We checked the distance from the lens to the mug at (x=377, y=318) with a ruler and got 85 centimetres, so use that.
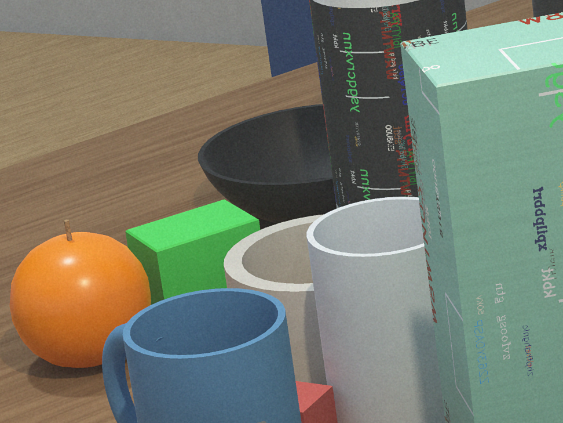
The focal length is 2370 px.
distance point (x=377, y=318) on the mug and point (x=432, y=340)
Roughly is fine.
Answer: 2 centimetres
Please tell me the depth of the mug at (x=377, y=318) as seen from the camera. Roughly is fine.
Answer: No need to estimate: it's 85 centimetres.
